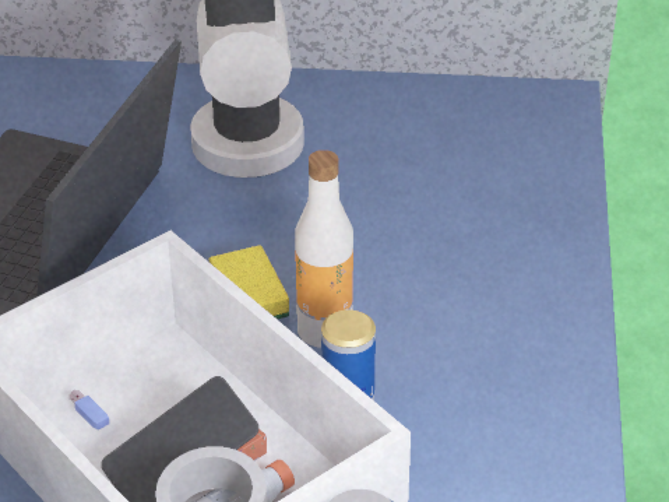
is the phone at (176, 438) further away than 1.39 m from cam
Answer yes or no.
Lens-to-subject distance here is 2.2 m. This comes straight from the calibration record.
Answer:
yes
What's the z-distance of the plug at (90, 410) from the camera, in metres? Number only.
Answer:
2.31
